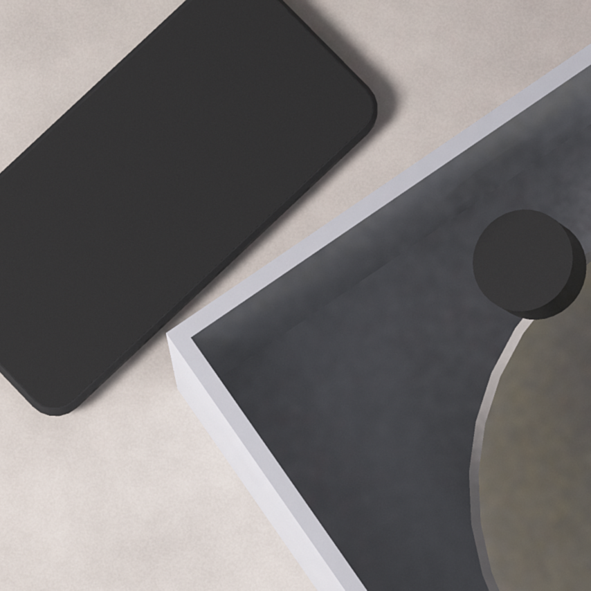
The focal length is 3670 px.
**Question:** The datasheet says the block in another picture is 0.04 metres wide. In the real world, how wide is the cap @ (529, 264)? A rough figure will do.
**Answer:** 0.04 metres

